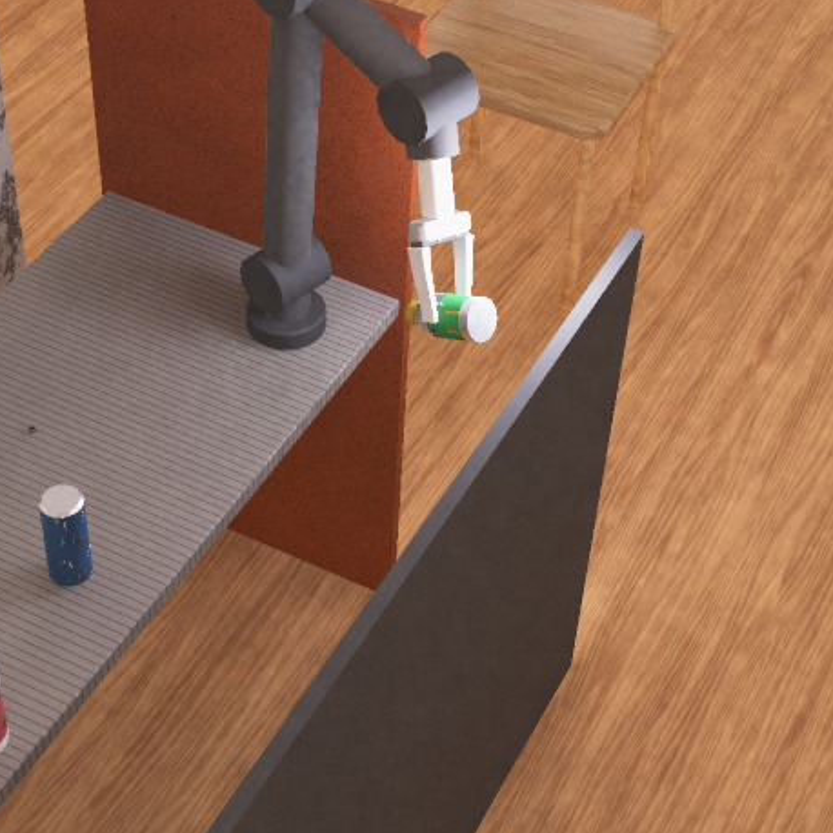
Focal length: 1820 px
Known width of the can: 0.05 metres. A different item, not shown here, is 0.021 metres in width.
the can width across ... 0.05 metres
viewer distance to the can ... 2.03 metres
